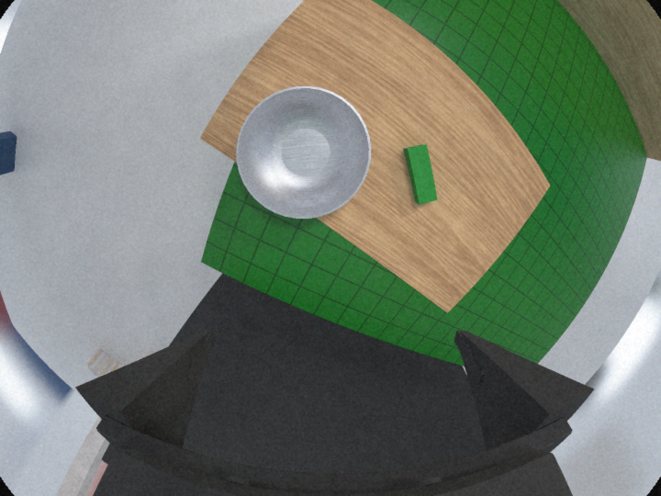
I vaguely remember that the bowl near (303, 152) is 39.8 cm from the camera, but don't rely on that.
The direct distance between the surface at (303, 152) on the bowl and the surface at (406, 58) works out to 22.7 cm.
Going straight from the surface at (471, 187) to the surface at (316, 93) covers 29.6 cm.
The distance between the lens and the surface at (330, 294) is 45.3 cm.
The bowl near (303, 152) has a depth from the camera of 35.6 cm.
